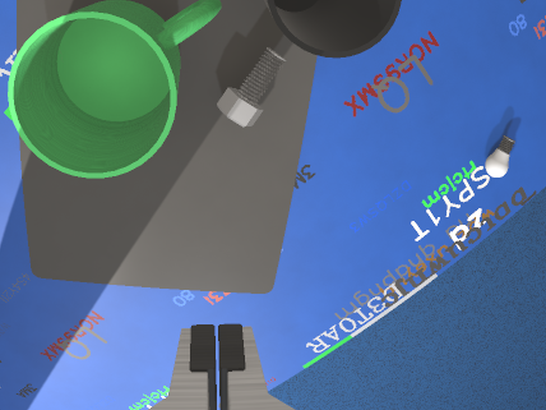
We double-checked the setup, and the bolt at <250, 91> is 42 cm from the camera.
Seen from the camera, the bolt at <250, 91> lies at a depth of 42 cm.
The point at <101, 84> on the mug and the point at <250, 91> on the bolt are 13.8 cm apart.
